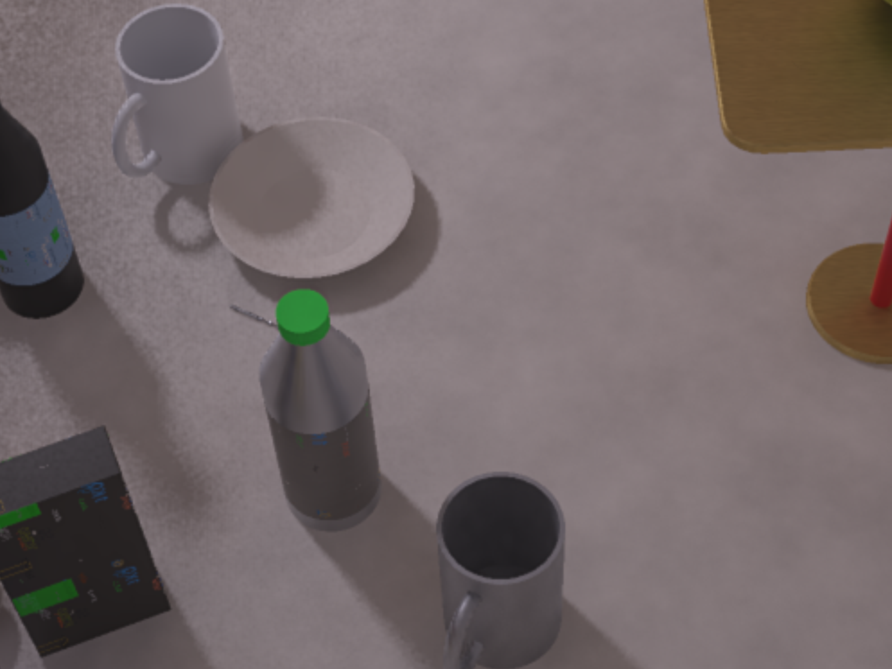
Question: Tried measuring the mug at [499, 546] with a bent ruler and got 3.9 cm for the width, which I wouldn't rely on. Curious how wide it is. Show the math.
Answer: Depth ≈ 103.7 cm
Endpoints: (441, 579), (562, 572)
Size in pixels = √((562 - 441)² + (579 - 572)²) = 121 px
Focal length ≈ 1820 px
Real size = depth × size in pixels / focal length = 103.7 × 121 / 1820 = 6.9 cm
